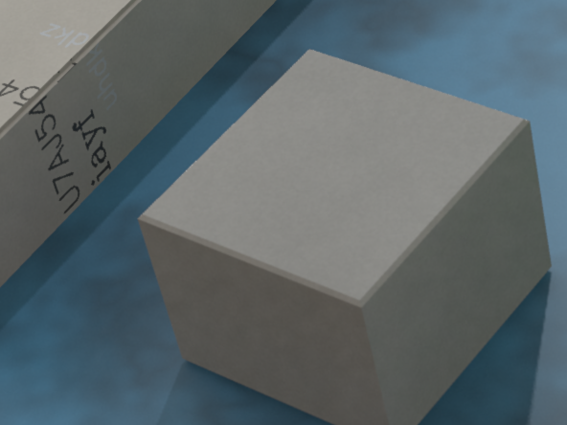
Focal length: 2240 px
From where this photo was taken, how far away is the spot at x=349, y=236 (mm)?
350
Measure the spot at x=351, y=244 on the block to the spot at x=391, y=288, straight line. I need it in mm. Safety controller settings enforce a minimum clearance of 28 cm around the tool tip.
10
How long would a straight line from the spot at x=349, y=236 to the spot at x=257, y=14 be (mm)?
113
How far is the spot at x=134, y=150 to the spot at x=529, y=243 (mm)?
91
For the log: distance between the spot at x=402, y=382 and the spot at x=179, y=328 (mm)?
44
